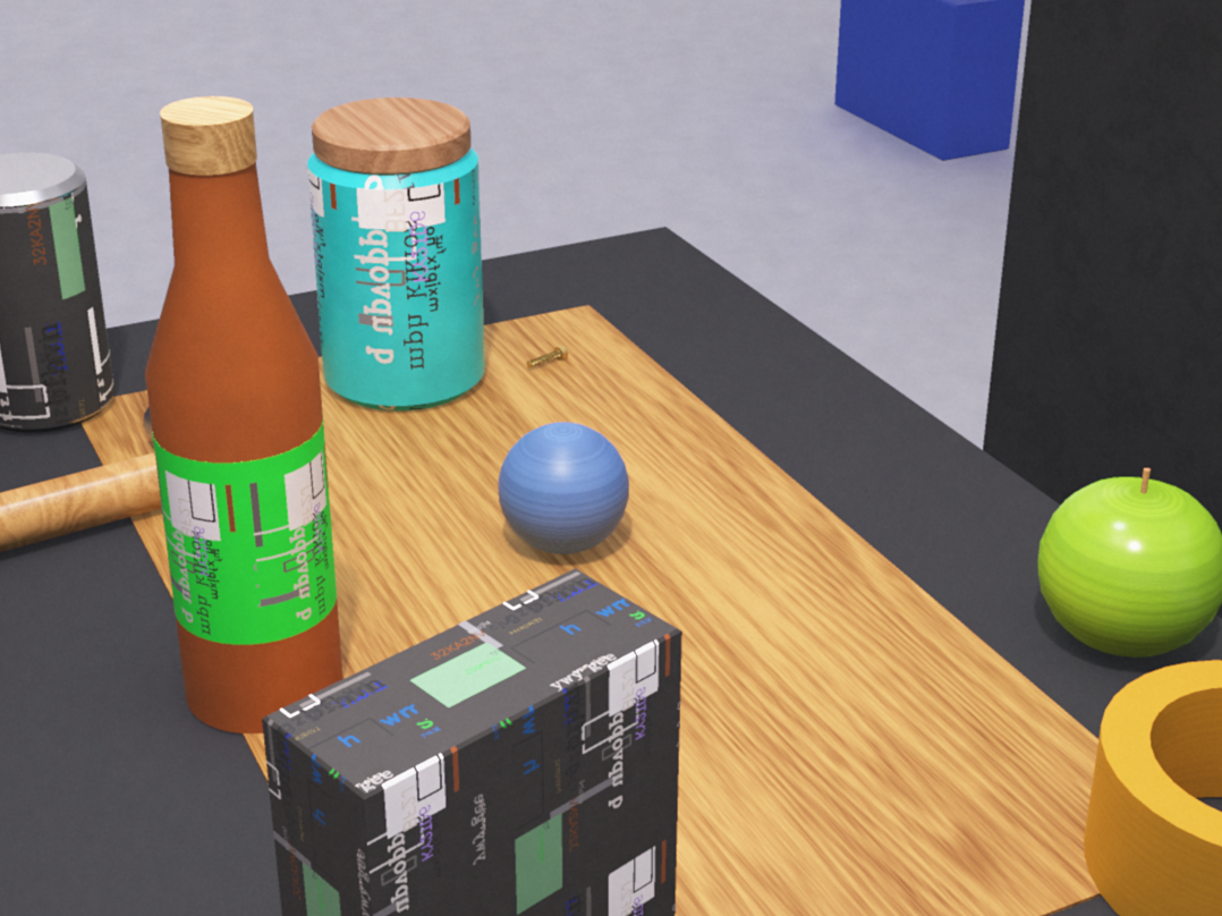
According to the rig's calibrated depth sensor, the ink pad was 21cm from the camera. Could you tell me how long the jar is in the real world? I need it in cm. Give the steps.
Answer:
Depth: about 92.1 cm
Opposite edges: (388, 97), (407, 409)
Size in pixels = sqrt((407 - 388)^2 + (409 - 97)^2) = 313 px
Focal length: about 1870 px
Actual size = depth * size in pixels / focal length = 92.1 * 313 / 1870 = 15.4 cm
